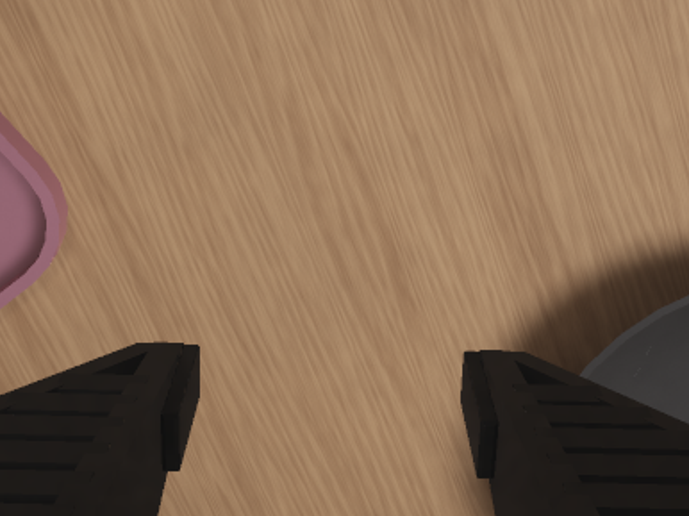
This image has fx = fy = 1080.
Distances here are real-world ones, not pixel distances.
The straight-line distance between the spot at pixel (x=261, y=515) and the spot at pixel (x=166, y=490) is 4 centimeters.
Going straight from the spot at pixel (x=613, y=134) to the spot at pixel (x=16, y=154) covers 20.9 centimeters.
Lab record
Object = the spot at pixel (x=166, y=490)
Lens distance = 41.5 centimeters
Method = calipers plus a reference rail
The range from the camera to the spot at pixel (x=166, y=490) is 41.5 centimeters.
